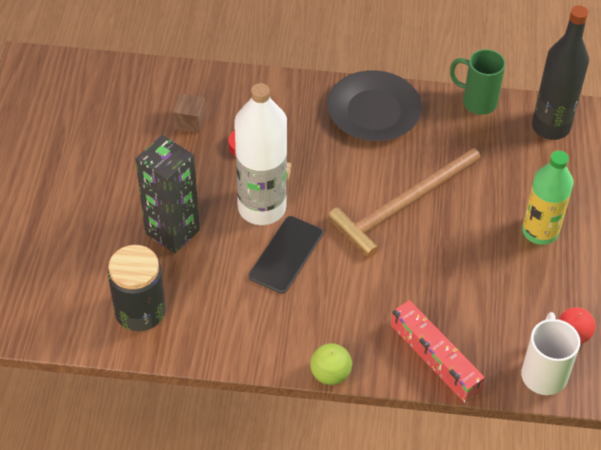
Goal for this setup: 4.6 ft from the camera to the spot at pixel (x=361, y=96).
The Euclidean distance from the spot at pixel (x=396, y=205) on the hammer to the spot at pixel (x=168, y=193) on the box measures 1.4 ft.
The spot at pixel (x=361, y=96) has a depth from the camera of 8.6 ft.
